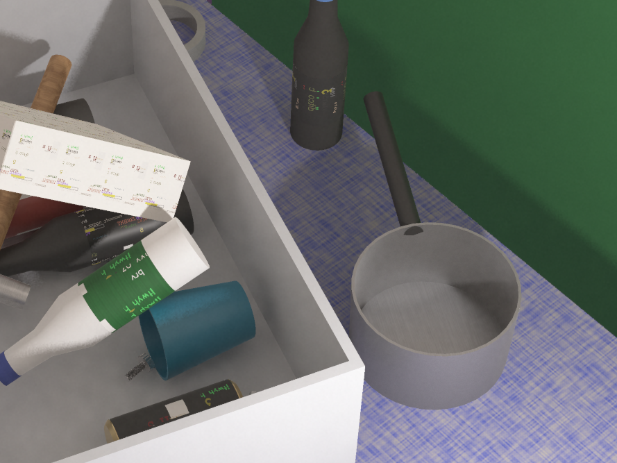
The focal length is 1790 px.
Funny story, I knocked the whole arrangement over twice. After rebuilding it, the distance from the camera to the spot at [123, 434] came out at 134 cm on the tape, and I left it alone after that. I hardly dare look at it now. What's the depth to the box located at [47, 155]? Depth: 130 cm.
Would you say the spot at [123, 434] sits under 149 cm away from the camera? Yep.
